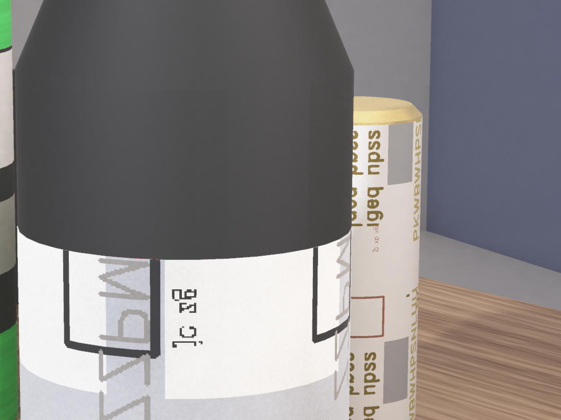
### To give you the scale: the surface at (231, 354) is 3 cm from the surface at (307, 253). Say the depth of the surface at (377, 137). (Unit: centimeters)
80

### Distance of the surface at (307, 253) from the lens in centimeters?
44.3

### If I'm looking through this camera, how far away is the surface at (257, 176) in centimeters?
43.1

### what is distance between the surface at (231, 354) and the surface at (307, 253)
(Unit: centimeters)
3

